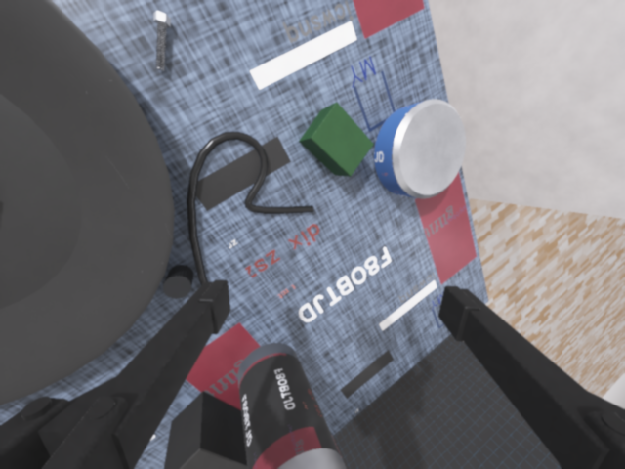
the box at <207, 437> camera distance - 20 centimetres.
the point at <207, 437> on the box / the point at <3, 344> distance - 15 centimetres.
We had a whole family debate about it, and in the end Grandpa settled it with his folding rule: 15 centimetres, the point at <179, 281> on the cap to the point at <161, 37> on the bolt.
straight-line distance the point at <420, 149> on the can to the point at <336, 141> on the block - 7 centimetres.
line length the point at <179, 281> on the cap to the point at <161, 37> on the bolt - 15 centimetres.
